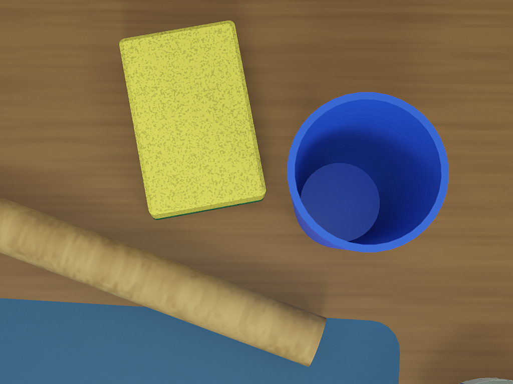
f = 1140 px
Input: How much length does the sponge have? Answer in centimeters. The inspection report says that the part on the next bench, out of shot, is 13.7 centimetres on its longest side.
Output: 8.8
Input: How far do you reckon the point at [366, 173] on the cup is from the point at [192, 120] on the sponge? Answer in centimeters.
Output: 9.2
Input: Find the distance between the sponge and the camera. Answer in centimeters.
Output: 54.2
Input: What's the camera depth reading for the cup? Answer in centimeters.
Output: 56.4
